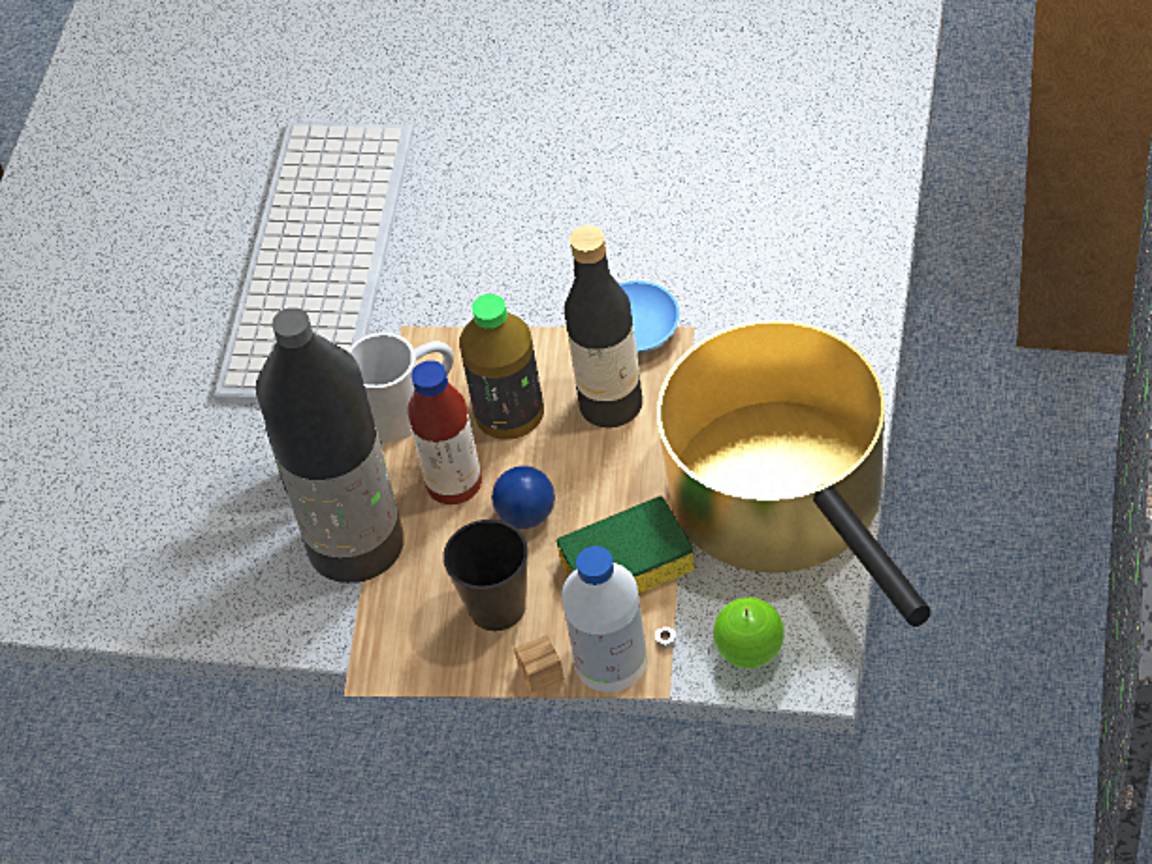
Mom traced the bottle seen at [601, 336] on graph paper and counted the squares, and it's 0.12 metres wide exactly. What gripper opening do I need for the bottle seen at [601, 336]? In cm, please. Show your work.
Physical size = 12.0 cm, as given
So the width is 12.0 cm.
